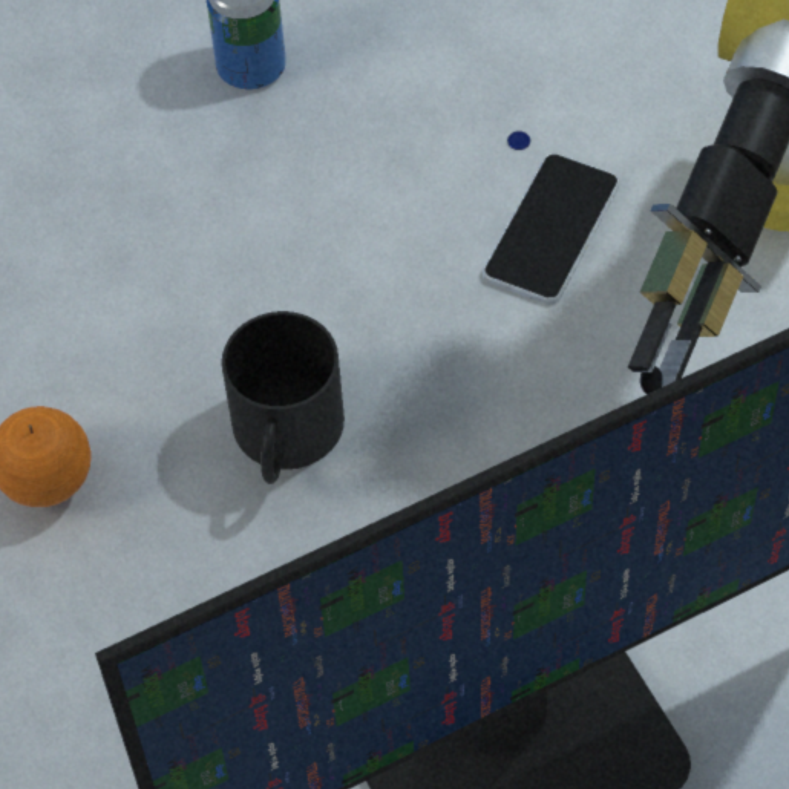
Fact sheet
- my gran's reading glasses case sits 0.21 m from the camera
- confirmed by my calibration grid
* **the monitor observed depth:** 1.51 m
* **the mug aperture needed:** 0.09 m
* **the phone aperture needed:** 0.07 m
